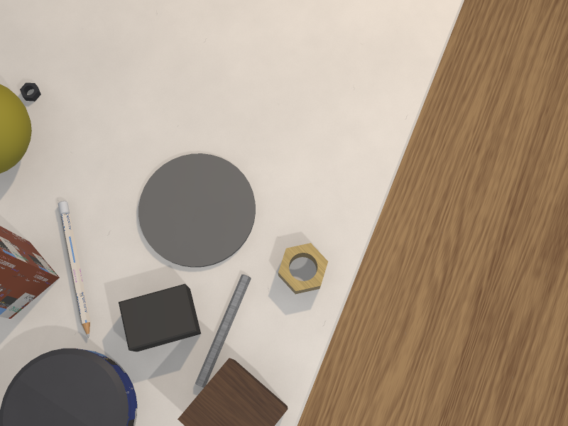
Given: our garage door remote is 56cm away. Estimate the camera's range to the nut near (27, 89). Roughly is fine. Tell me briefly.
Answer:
Approximately 51cm.
